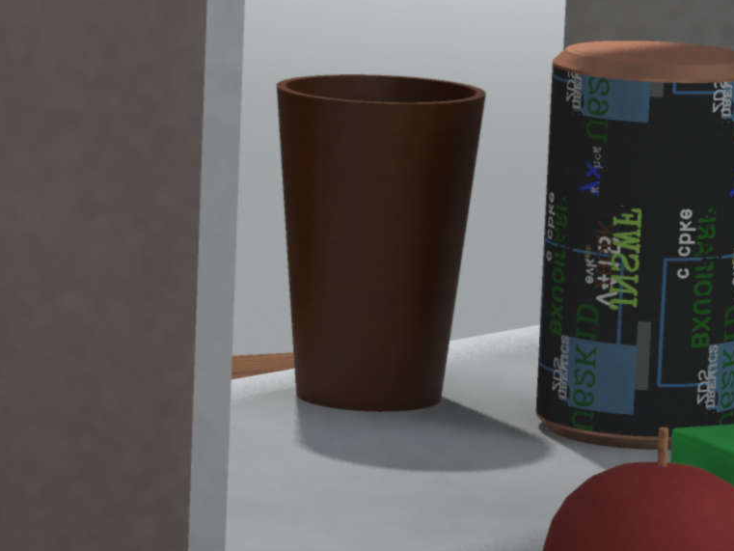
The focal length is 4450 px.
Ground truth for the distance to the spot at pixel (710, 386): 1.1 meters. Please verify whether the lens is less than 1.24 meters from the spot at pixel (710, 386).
yes
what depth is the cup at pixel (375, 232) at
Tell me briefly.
Depth: 1.12 meters.
